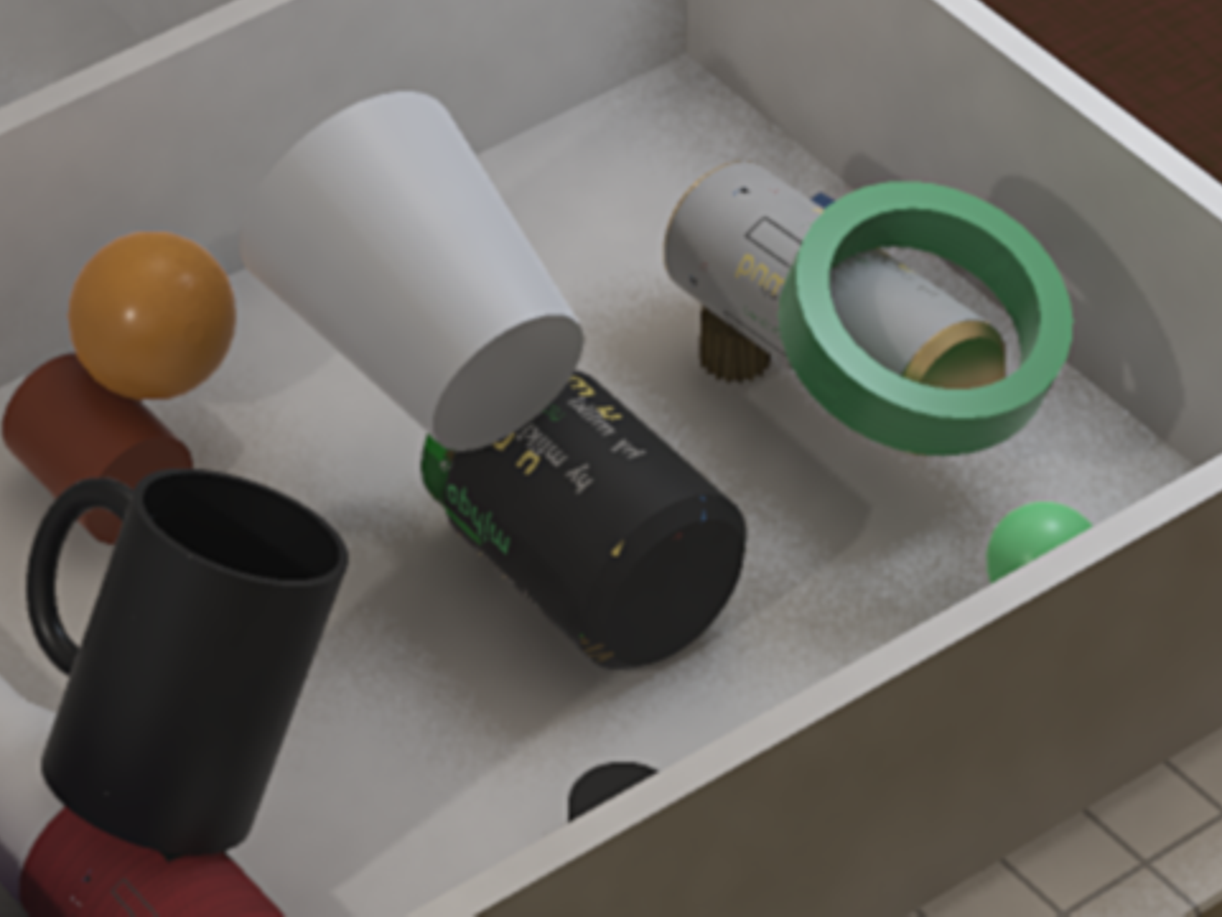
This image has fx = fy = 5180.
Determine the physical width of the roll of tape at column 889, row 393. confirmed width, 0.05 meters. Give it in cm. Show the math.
Real size = 5.0 cm (from the question)
Answer: 5.0 cm
